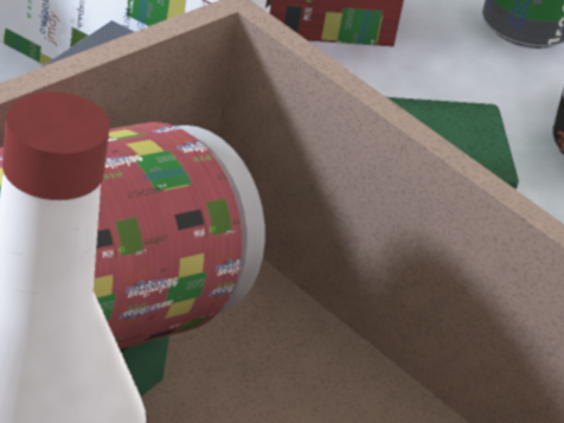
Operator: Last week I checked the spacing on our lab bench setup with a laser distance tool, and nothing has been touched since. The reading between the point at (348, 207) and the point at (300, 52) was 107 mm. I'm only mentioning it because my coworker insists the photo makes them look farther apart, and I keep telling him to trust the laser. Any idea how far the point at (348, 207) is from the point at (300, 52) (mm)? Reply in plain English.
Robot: Straight-line distance, the point at (348, 207) to the point at (300, 52): 107 mm.
